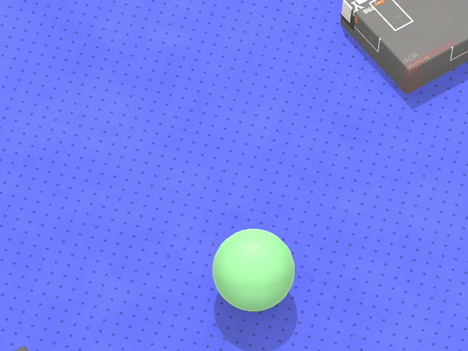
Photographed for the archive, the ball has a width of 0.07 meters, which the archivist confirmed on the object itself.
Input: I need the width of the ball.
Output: 0.07 meters
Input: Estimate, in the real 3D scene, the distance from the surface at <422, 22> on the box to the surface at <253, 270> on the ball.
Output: 0.34 meters
